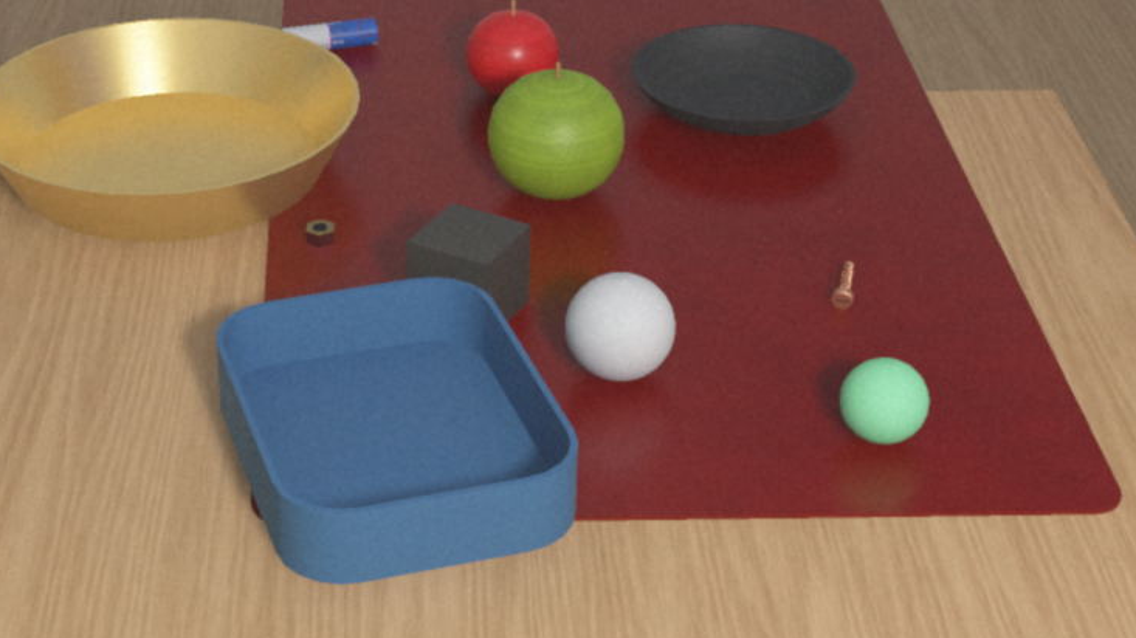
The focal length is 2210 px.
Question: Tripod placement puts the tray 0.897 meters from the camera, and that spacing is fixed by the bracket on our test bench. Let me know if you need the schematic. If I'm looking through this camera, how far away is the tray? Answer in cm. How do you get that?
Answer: Distance = 89.7 cm, as given
Answer: 89.7 cm
